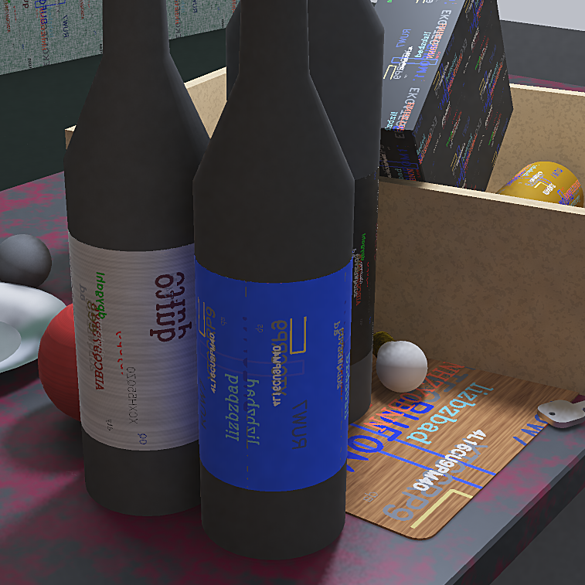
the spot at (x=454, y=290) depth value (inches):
30.5
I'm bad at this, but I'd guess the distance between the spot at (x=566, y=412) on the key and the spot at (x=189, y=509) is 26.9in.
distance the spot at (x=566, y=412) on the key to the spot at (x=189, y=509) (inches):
9.6
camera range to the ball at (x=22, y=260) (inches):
34.6
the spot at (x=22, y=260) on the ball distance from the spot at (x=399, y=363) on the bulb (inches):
12.1
